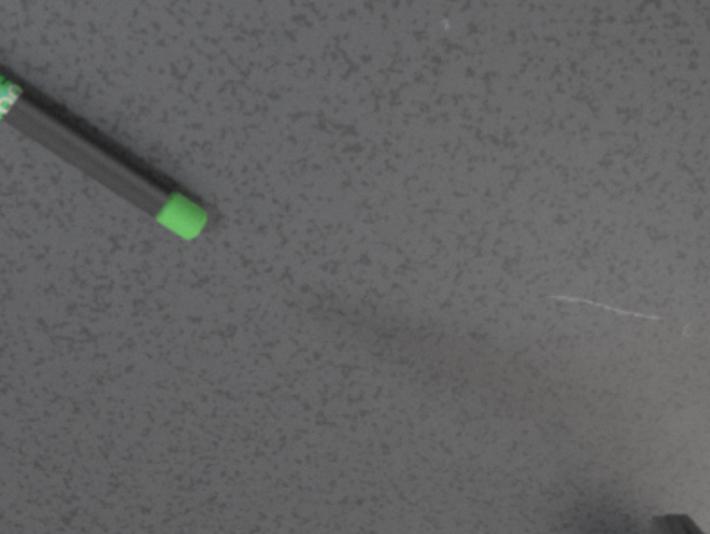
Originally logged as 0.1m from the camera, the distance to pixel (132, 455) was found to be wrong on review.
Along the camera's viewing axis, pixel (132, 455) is 0.22m out.
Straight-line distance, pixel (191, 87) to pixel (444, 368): 0.1m.
